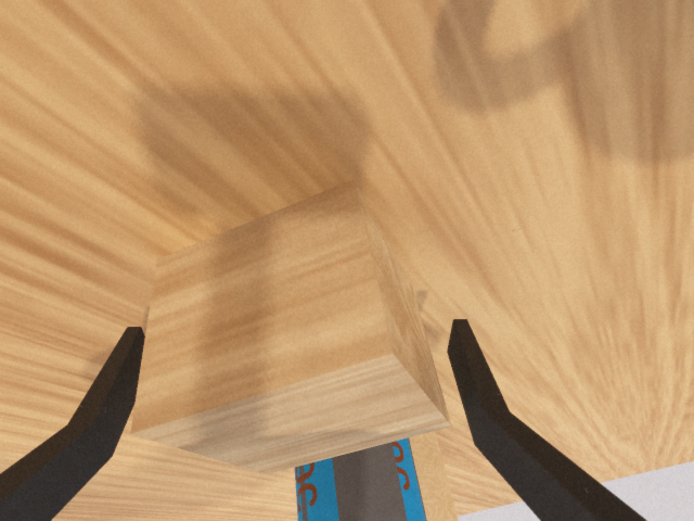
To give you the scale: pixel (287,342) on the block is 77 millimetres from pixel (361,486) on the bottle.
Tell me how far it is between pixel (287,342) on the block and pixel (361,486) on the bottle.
77 millimetres.
